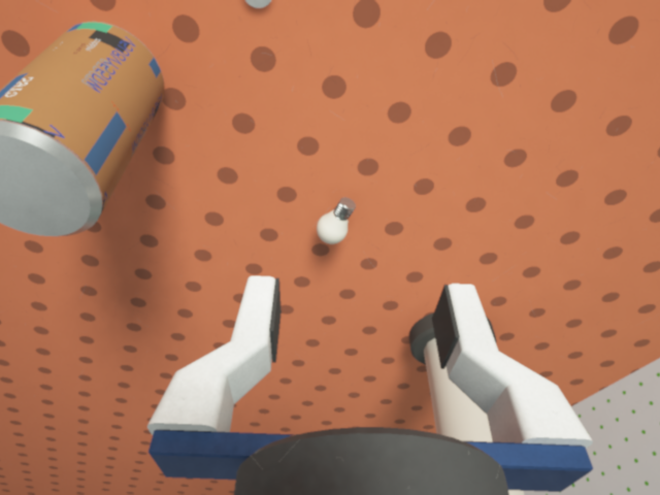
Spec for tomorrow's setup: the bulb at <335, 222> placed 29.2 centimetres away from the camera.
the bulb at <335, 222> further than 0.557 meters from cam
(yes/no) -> No.
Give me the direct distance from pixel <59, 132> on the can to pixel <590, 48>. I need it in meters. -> 0.298 meters.
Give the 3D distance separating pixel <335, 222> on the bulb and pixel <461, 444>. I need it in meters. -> 0.268 meters.
